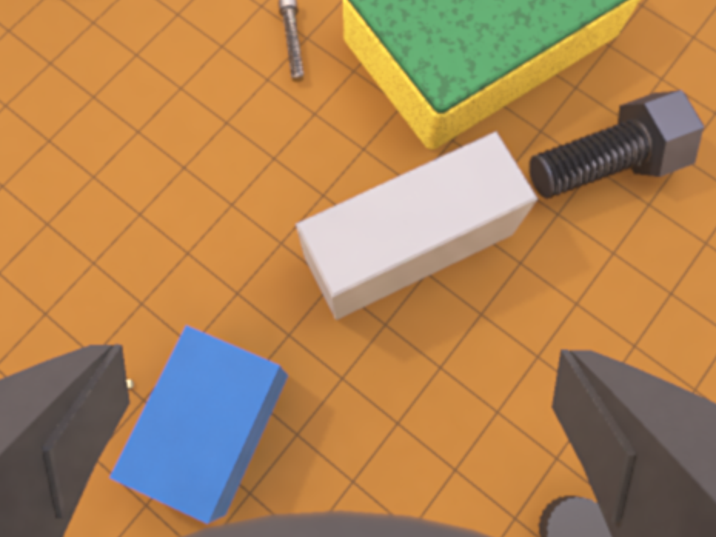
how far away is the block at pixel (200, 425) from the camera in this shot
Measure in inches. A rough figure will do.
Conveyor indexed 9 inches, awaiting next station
9 inches
